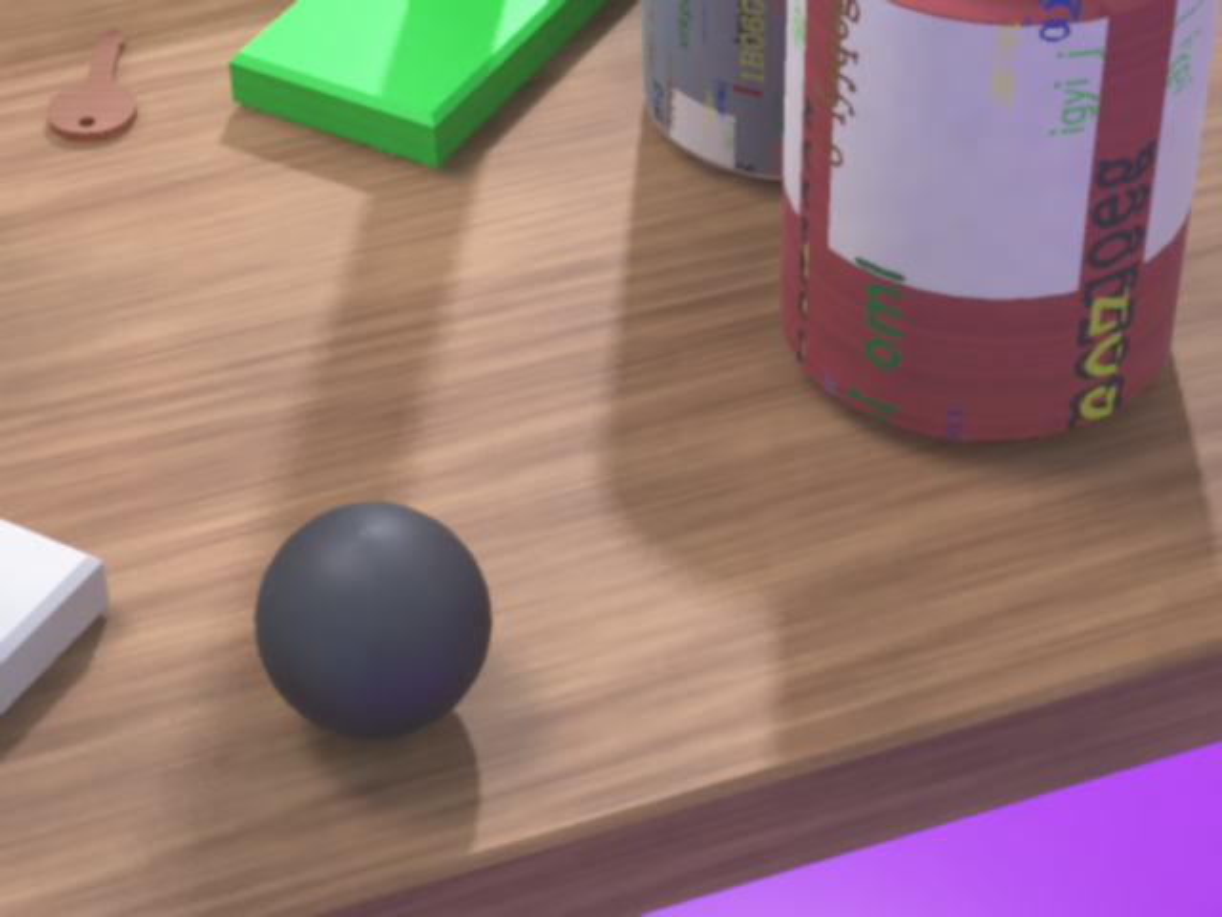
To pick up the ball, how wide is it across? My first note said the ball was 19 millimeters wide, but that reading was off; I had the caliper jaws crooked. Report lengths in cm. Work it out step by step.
Depth ≈ 51.9 cm
Edge pixels: (289, 704), (457, 536)
Size in the image = sqrt((457 - 289)^2 + (704 - 536)^2) = 238 px
Focal length ≈ 2920 px
Actual size = depth * size in the image / focal length = 51.9 * 238 / 2920 = 4.2 cm
